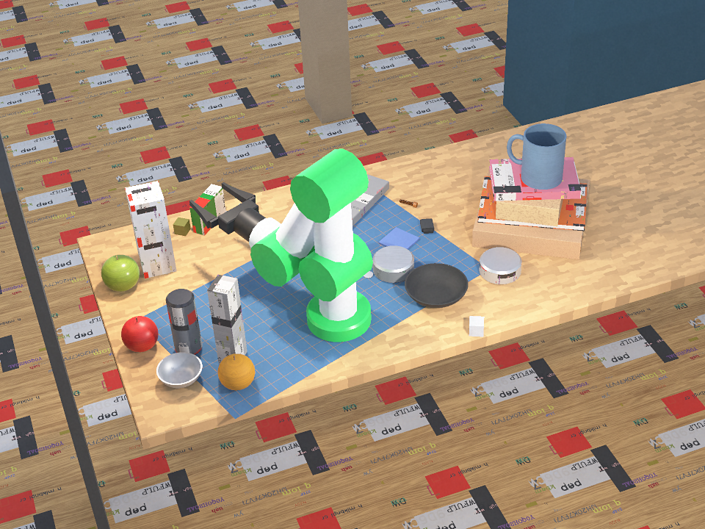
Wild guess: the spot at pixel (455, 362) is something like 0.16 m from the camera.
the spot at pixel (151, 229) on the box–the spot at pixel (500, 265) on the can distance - 0.71 m
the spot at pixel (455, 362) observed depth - 3.37 m
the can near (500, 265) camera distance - 2.36 m
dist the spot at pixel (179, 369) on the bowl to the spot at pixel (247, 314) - 0.19 m
